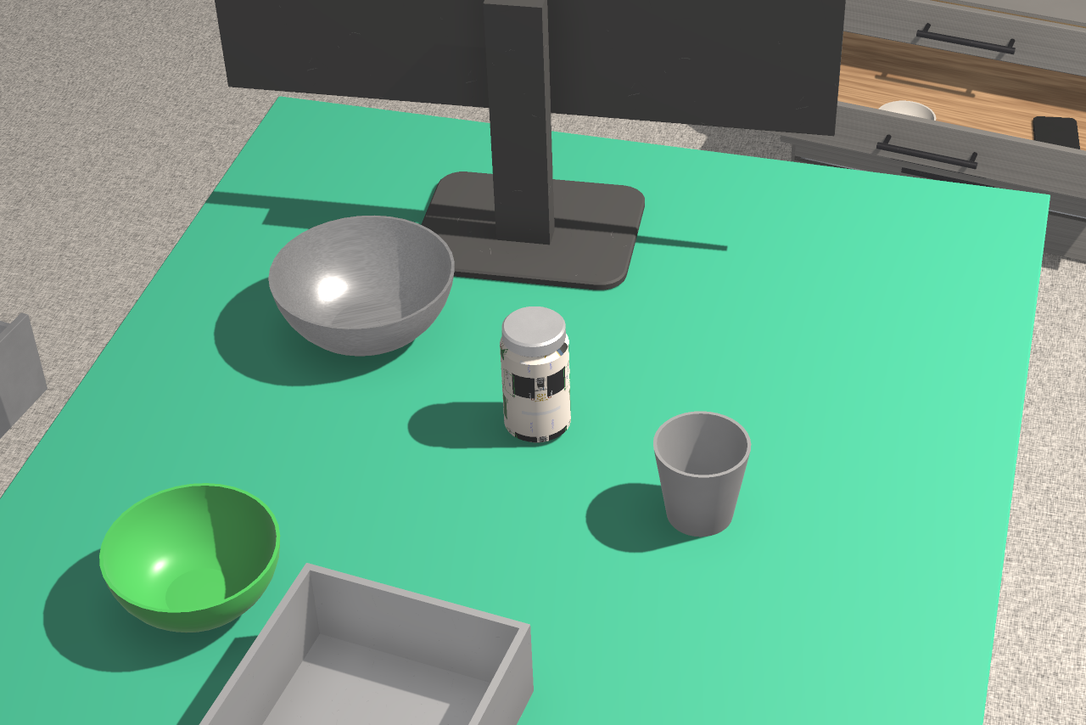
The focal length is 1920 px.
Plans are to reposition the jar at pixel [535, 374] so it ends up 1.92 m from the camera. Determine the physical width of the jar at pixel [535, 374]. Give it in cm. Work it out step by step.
Distance ≈ 167.4 cm
Edges: (501, 375), (568, 373)
Apparent size = sqrt((568 - 501)^2 + (375 - 373)^2) = 67 px
Real size = distance * apparent size / focal length = 167.4 * 67 / 1920 = 5.8 cm
